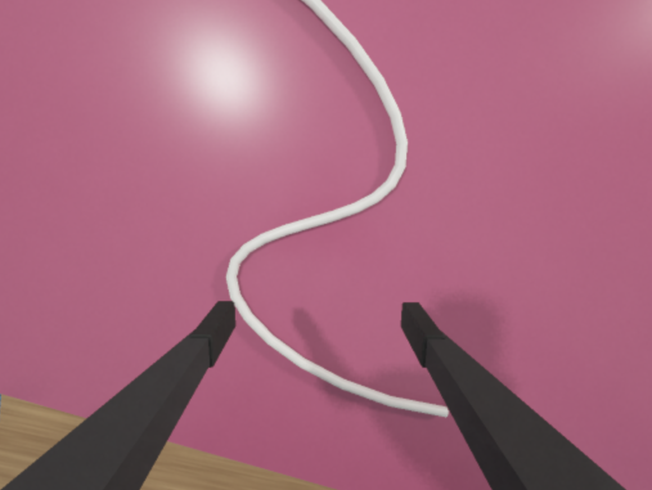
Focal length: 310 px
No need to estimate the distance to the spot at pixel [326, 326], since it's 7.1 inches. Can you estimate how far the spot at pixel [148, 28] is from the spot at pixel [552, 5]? 7.9 inches
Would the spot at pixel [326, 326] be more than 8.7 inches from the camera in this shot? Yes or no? no
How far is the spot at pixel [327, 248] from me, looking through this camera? 6.7 inches
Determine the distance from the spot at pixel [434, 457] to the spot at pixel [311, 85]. 9.2 inches
